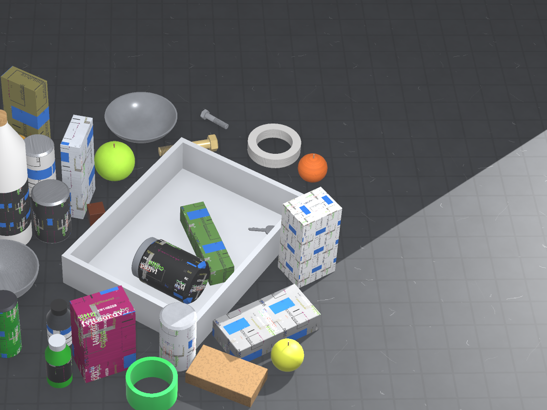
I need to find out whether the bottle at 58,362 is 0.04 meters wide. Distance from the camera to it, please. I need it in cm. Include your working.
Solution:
Physical size ≈ 4.5 cm
Edges: (45, 361), (71, 360)
Size in the image = √((71 - 45)² + (361 - 360)²) = 26 px
Focal length ≈ 1590 px
Depth = focal length × physical size / size in the image = 1590 × 4.5 / 26 = 275.2 cm
